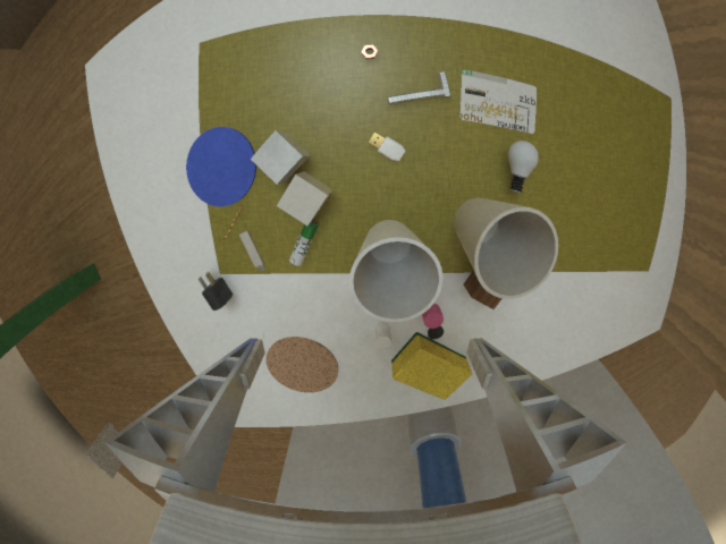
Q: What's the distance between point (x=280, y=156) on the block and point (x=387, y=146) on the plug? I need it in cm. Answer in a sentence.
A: My estimate is 9.9 centimeters.
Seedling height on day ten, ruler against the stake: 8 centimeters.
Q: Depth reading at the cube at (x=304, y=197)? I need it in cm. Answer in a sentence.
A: It's roughly 25.2 centimeters from the lens.
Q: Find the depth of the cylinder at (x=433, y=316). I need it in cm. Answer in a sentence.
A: I'd estimate 31.6 centimeters.
